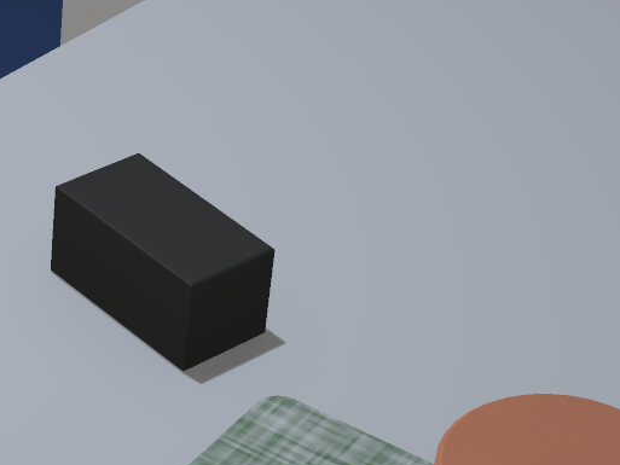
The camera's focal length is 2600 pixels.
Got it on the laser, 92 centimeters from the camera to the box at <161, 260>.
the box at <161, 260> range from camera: 92 centimeters
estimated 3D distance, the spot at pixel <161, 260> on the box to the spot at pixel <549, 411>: 21 centimeters
